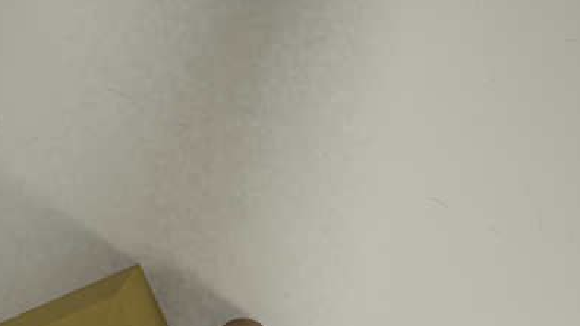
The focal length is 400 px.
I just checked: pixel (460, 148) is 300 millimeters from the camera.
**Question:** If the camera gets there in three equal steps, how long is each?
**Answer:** That comes to 100 millimeters.

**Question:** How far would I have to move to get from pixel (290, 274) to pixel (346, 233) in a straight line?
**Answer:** It comes to 48 millimeters.

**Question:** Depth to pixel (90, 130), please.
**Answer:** 249 millimeters from the camera.

